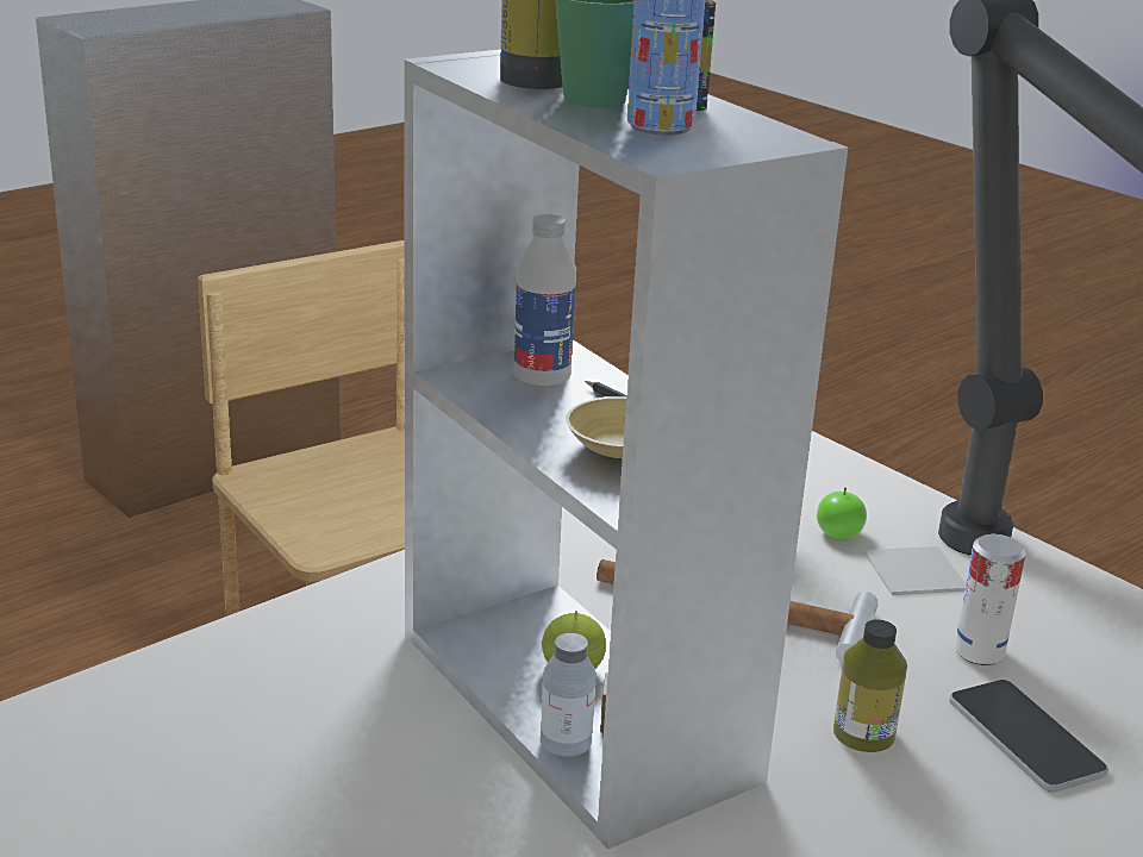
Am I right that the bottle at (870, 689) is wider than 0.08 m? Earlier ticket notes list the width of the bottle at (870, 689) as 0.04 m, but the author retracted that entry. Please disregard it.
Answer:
no
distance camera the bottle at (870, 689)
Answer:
approximately 1.47 m
